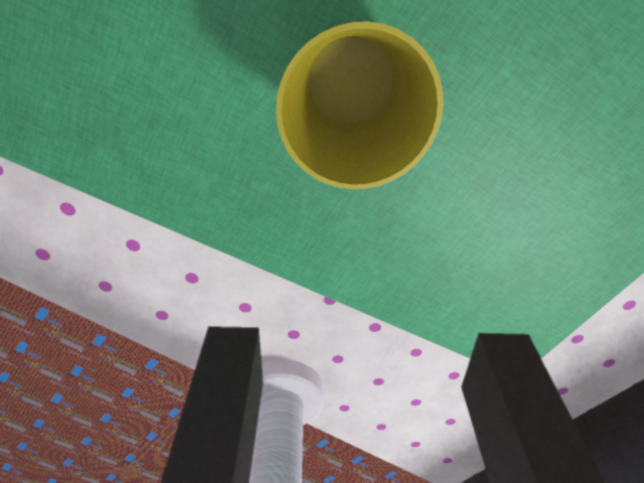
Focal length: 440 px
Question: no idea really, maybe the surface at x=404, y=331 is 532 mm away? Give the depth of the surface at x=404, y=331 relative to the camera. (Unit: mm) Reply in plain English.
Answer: Estimated at 438 mm.

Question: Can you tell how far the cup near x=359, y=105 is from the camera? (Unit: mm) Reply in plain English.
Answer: Around 310 mm.

